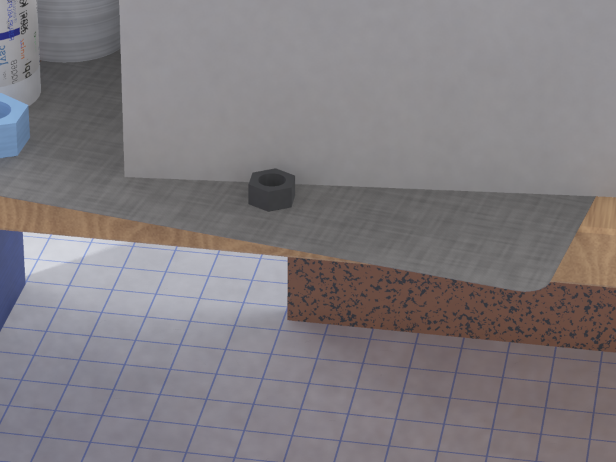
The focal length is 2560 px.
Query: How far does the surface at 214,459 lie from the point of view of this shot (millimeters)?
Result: 2373 millimeters
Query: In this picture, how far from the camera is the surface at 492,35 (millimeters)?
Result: 1105 millimeters
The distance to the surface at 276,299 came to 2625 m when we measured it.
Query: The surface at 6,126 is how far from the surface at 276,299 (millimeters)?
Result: 1474 millimeters
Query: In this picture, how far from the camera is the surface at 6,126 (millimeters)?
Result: 1159 millimeters
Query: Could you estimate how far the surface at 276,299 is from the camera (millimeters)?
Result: Roughly 2625 millimeters. The 2625 m figure must have the wrong number or unit.
